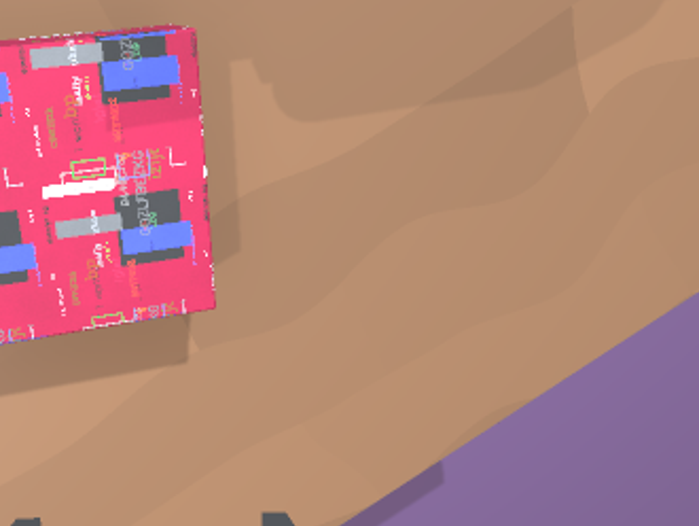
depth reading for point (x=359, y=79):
33cm.
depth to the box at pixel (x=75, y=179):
26cm.
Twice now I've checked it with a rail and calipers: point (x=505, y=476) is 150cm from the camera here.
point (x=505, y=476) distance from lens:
150cm.
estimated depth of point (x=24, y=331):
28cm.
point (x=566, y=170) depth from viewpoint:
39cm.
